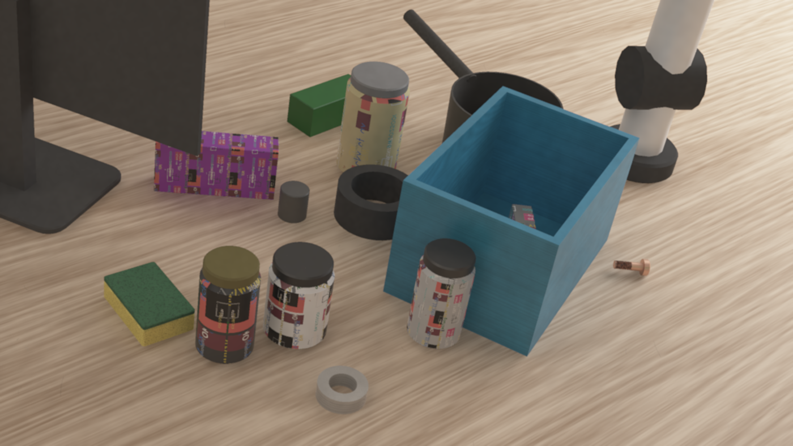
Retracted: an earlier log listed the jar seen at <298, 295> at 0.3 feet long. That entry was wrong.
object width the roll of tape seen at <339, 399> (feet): 0.2
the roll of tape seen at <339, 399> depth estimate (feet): 4.2
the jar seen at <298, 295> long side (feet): 0.4
